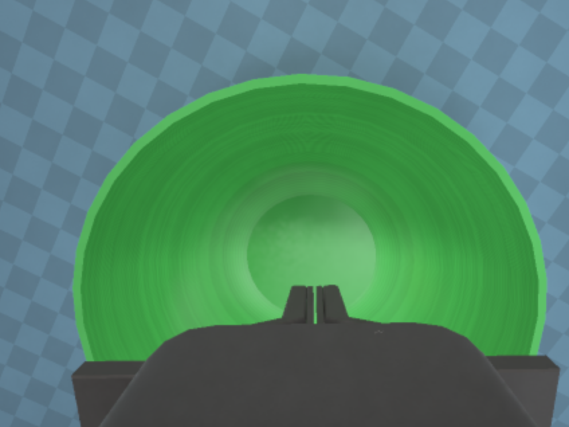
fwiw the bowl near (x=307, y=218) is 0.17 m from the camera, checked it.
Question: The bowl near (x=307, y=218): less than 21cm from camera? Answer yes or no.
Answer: Yes

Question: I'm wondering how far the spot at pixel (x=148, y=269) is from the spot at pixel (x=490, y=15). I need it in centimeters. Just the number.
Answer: 19.1

